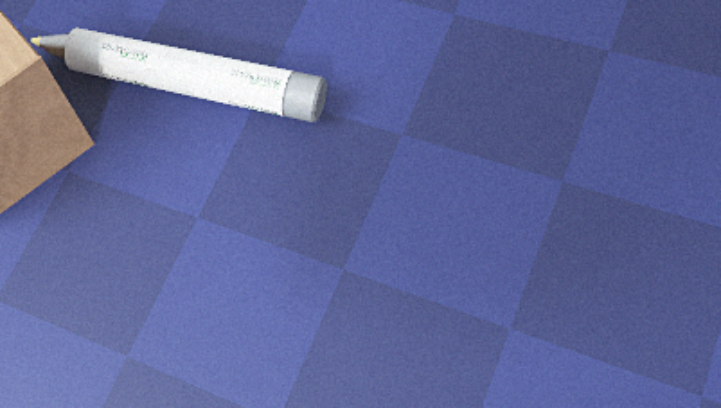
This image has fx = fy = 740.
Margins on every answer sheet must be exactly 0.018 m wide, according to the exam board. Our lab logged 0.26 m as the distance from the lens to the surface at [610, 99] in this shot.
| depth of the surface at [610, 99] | 0.26 m |
